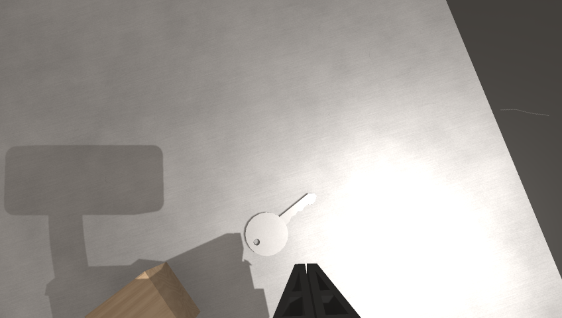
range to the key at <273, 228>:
0.215 m
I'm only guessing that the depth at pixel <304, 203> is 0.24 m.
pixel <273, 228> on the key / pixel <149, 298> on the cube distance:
0.079 m
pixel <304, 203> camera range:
0.219 m
